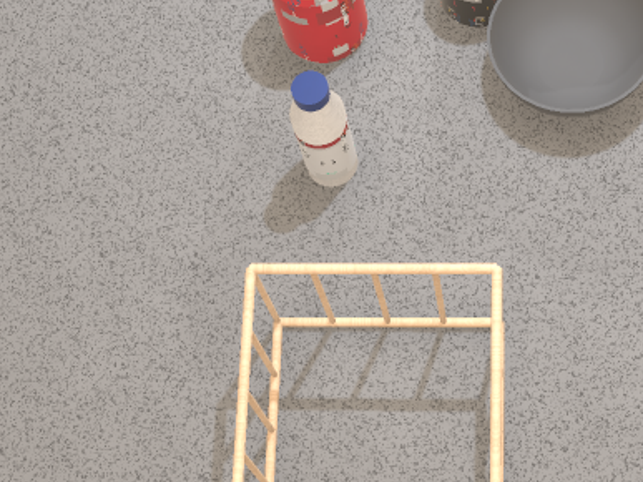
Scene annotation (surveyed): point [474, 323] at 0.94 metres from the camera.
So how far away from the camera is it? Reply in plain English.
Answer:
Depth: 0.94 metres.
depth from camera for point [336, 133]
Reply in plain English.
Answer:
Depth: 0.93 metres.
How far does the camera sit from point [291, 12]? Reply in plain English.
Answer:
0.97 metres from the camera.
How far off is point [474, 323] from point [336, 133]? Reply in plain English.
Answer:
Straight line: 0.15 metres.
